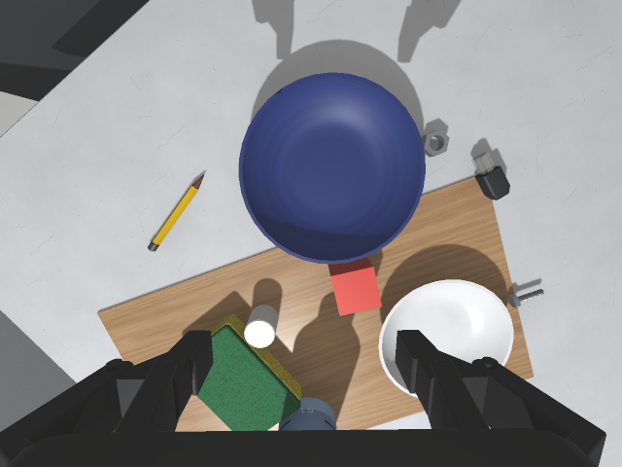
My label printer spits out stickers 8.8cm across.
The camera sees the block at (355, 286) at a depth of 23.5cm.
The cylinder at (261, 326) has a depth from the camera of 24.8cm.
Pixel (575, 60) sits 23.7cm from the camera.
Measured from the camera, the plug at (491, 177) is 23.9cm away.
